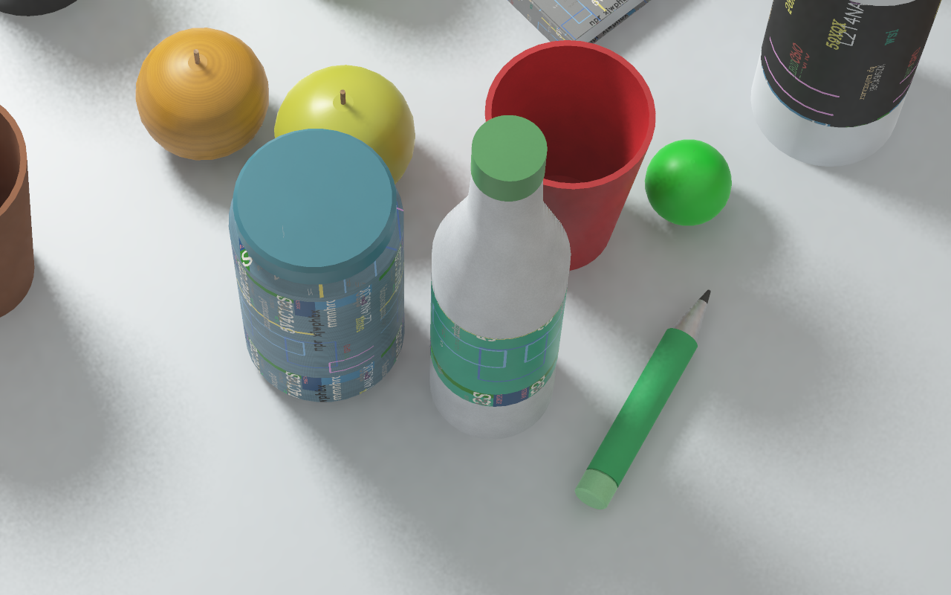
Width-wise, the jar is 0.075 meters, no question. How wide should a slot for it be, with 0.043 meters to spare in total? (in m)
0.118 meters
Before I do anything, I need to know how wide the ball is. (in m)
0.042 meters
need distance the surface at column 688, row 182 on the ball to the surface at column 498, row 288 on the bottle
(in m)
0.186 meters
